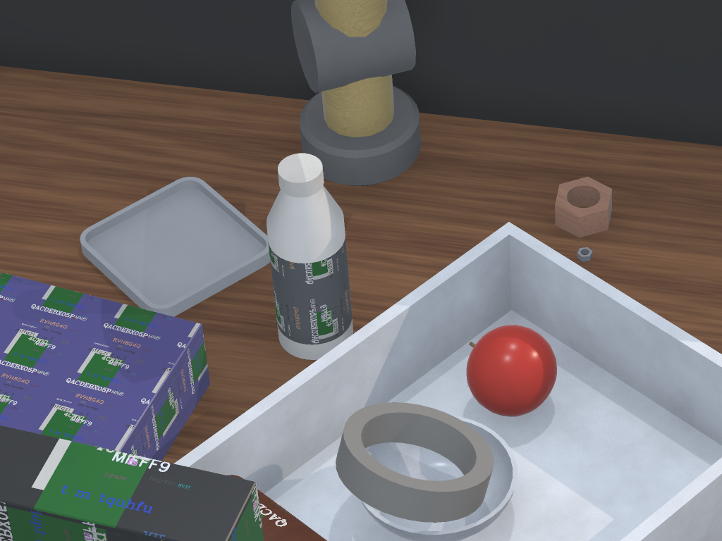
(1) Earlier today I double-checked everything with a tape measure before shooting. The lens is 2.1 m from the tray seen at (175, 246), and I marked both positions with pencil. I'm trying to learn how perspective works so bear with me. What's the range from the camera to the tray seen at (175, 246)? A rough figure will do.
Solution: 2.1 m
